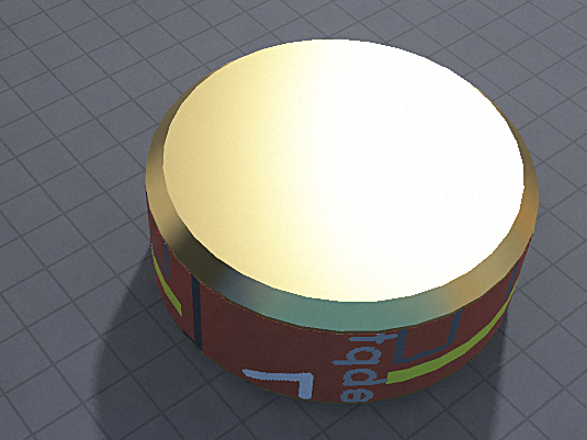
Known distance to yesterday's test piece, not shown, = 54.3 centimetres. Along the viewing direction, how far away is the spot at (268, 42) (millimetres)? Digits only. 297
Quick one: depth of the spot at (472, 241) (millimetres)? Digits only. 206
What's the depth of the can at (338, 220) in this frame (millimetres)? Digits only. 208
